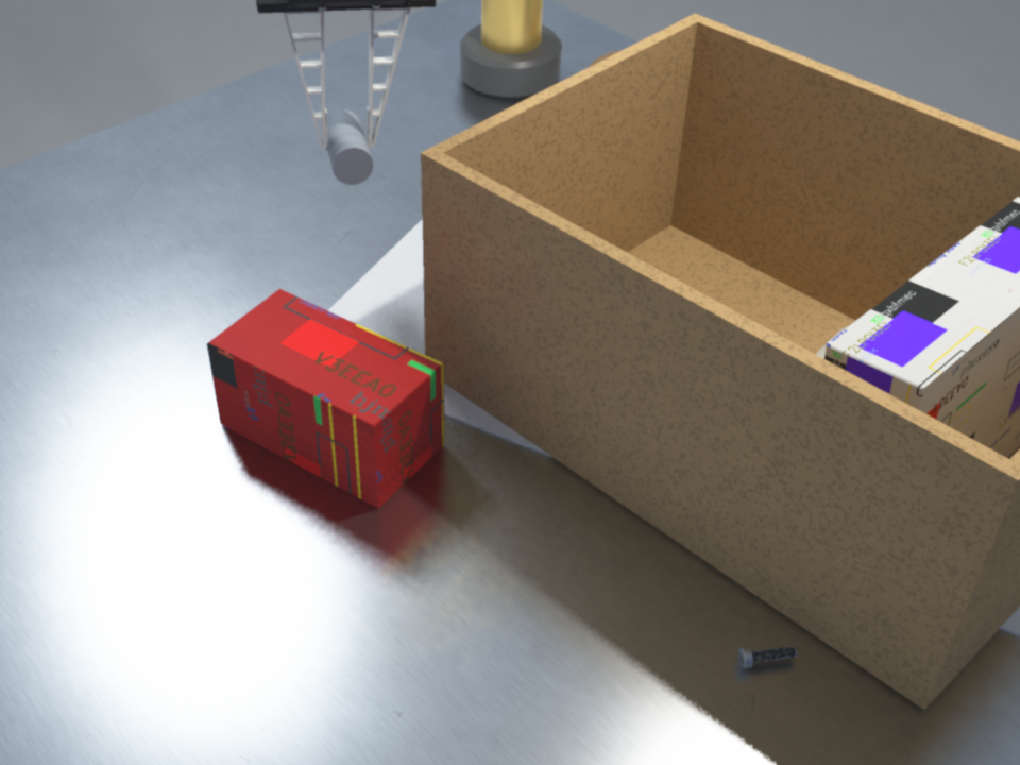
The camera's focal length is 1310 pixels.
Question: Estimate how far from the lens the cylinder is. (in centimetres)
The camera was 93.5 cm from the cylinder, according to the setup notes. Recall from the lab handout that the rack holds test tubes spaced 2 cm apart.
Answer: The depth is 93.5 cm.

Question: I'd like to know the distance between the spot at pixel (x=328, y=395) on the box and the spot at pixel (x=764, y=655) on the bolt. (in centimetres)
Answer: It comes to 31.1 cm.

